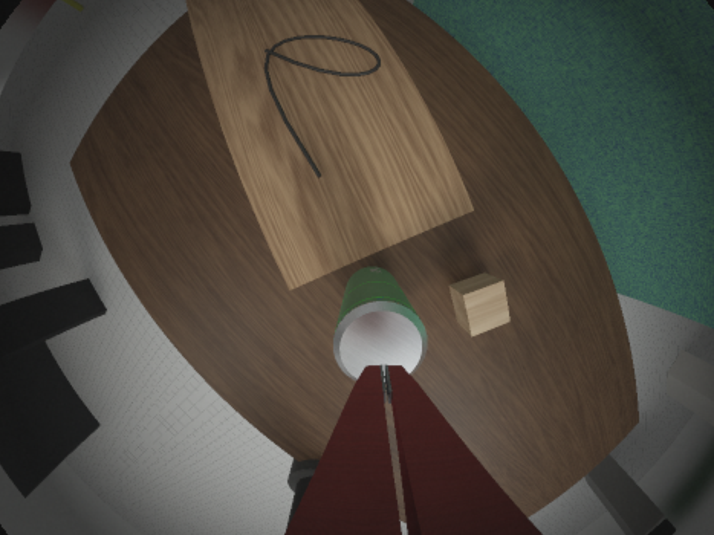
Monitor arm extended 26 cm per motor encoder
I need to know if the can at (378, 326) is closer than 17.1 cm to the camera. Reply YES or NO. YES
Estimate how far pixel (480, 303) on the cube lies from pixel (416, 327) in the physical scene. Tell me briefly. About 12.2 cm.
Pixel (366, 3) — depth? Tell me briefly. Approximately 22.3 cm.
